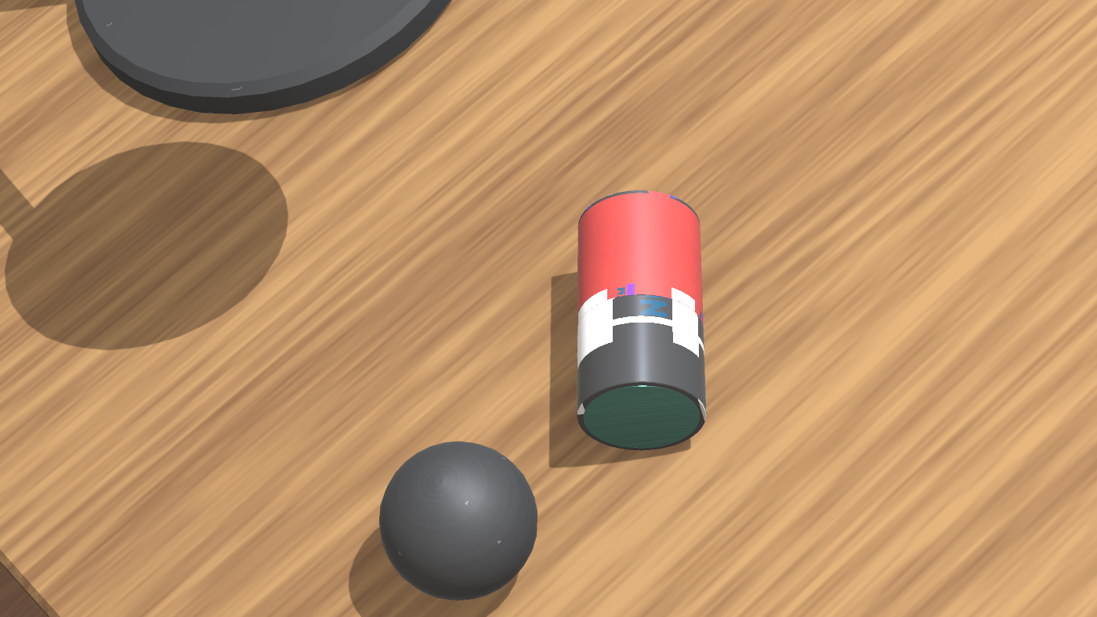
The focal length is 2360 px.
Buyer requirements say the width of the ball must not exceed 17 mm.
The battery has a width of 32 mm.
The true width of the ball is 39 mm.
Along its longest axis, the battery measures 68 mm.
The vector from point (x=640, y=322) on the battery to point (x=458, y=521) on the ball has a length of 71 mm.
